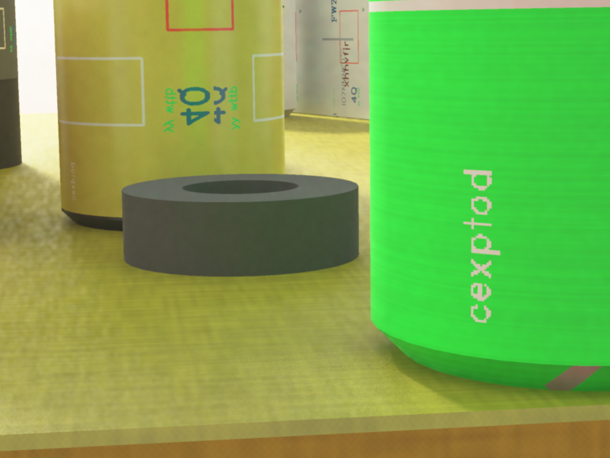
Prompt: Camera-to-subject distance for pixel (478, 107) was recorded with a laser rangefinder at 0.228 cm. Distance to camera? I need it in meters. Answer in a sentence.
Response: 0.228 cm can't be right. It looks like about 0.228m.

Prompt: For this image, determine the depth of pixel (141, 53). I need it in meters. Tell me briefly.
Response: Close to 0.409m.

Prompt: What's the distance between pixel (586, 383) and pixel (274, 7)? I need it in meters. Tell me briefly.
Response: About 0.227m, straight-line.

